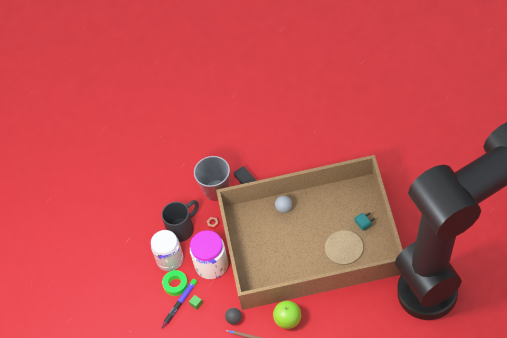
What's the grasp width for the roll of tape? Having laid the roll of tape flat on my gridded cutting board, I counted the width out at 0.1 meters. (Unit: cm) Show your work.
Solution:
True span = 10.0 cm (as stated)
So the width is 10.0 cm.
